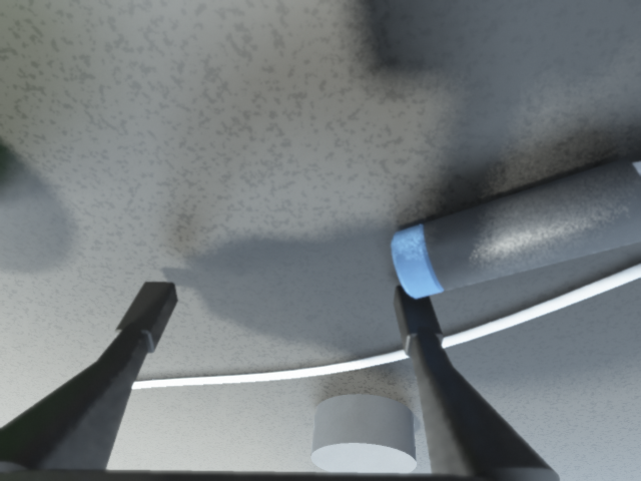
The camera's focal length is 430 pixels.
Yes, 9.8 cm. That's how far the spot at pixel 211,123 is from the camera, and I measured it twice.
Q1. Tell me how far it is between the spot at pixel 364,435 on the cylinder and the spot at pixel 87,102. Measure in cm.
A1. about 15.5 cm

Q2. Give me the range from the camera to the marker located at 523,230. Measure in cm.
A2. about 9.3 cm

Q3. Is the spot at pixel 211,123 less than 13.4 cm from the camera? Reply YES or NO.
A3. YES

